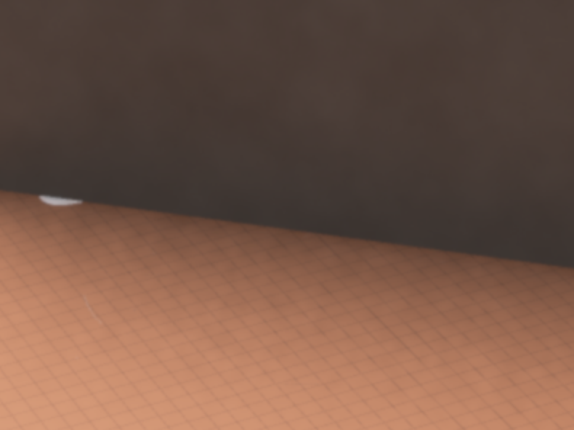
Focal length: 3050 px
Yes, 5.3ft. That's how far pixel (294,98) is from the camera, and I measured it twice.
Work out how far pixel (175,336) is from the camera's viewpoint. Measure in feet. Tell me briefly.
5.1ft.
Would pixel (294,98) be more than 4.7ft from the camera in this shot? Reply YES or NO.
YES.
